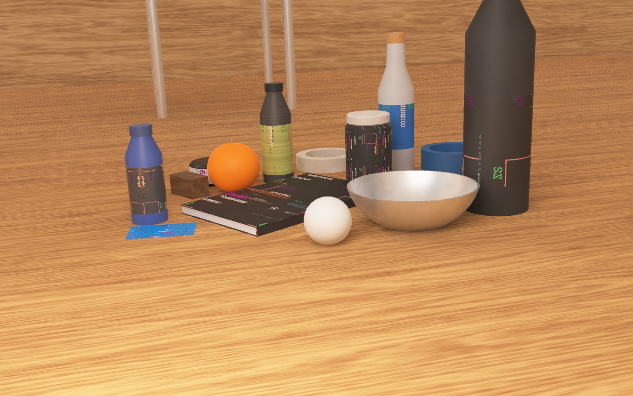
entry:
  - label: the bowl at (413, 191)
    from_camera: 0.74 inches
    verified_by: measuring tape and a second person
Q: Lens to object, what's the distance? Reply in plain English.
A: 0.74 inches can't be right. It looks like about 36.9 inches.
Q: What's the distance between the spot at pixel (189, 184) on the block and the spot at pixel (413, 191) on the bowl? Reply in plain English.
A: They're about 13.4 inches apart.
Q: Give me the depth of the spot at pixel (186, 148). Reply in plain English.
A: Roughly 57.8 inches.
